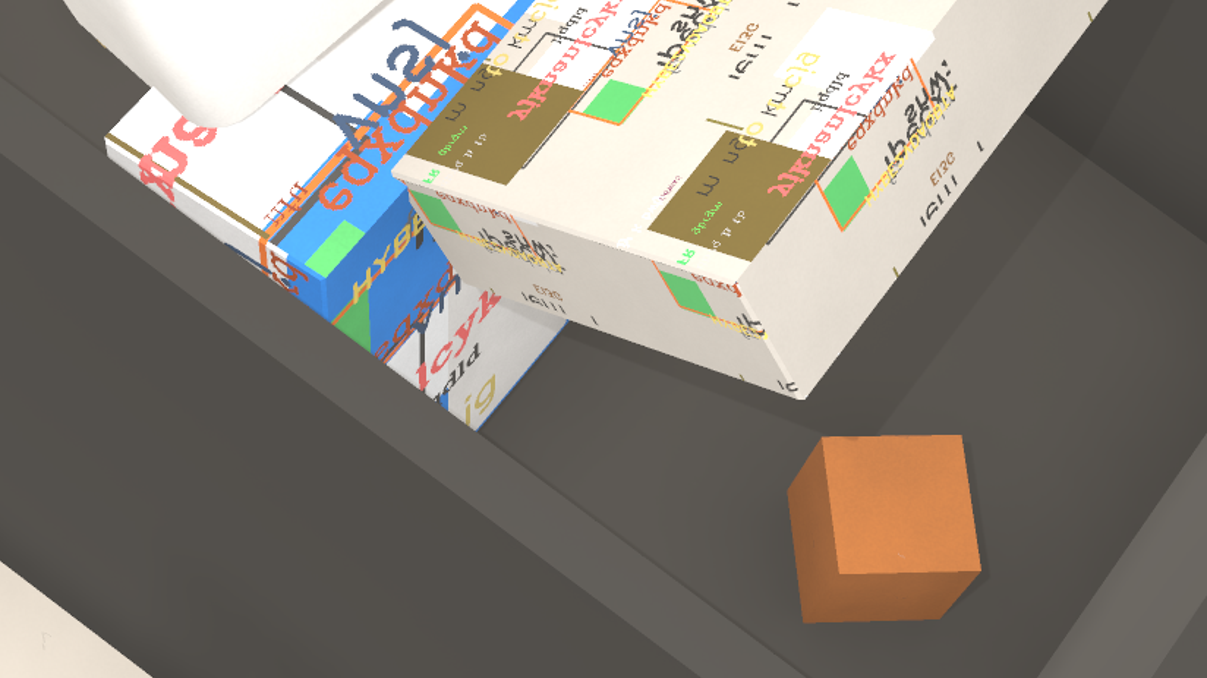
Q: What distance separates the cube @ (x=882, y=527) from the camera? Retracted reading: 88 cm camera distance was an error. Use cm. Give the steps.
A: Physical span ≈ 4.9 cm
Edge pixels: (792, 530), (974, 525)
Apparent span = sqrt((974 - 792)^2 + (530 - 525)^2) = 182 px
Focal length ≈ 2980 px
Distance from the camera = focal length * physical span / apparent span = 2980 * 4.9 / 182 = 80.2 cm
